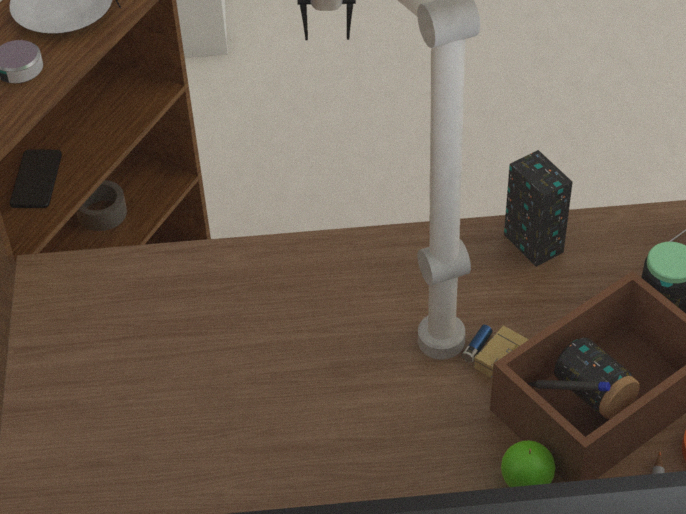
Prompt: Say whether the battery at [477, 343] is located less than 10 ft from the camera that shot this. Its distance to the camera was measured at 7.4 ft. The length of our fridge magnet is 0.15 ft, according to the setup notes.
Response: yes

